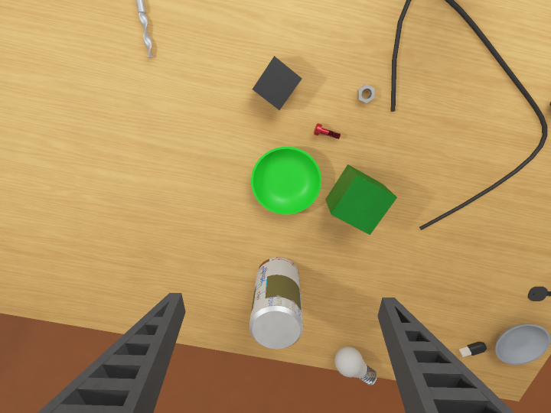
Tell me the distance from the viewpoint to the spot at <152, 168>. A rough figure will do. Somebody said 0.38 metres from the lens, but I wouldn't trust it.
Depth: 0.43 metres.

